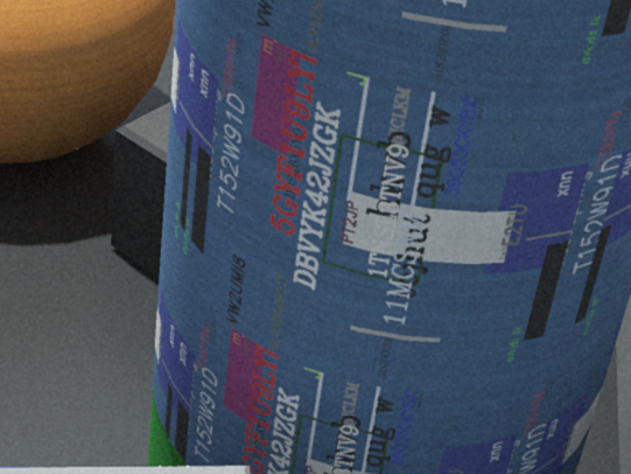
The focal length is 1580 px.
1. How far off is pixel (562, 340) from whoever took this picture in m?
0.229 m or so.
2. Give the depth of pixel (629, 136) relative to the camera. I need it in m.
The depth is 0.208 m.
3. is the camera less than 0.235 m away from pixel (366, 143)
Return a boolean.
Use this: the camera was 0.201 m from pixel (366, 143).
True
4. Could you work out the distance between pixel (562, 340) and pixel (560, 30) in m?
I get 0.056 m.
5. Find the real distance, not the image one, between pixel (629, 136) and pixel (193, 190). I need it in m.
I get 0.063 m.
